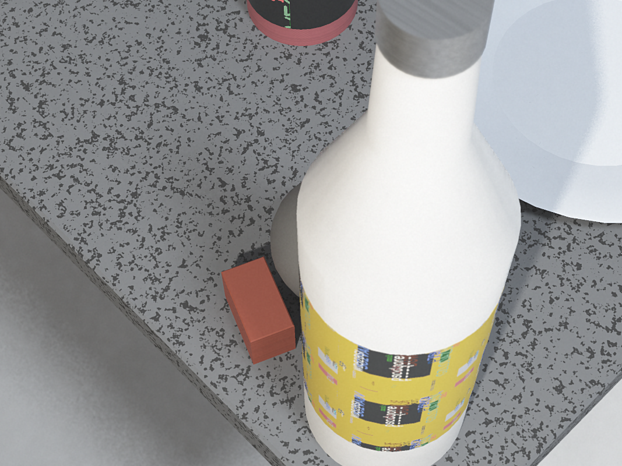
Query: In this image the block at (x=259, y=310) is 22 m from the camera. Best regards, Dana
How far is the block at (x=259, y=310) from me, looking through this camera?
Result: Roughly 22.3 inches. The 22 m figure must have the wrong number or unit.
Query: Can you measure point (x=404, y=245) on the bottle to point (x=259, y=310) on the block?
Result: about 7.9 inches
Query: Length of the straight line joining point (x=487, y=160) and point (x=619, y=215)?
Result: about 9.6 inches
